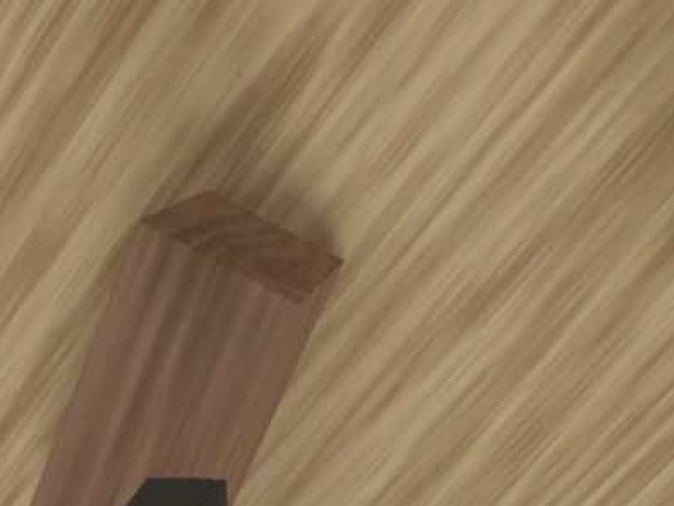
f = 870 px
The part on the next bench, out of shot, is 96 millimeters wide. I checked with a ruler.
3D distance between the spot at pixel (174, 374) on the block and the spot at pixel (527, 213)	65 millimeters
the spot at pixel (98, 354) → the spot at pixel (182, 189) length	35 millimeters
